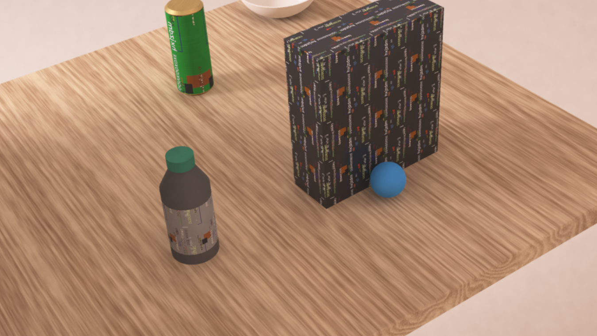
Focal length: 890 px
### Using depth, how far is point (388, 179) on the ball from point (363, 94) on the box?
0.108 meters

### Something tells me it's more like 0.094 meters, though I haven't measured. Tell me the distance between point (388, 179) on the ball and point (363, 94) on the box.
0.108 meters

